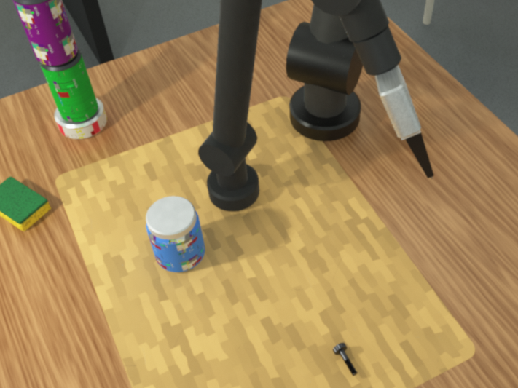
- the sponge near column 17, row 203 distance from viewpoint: 41 inches
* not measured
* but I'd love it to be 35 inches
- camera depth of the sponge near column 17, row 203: 41 inches
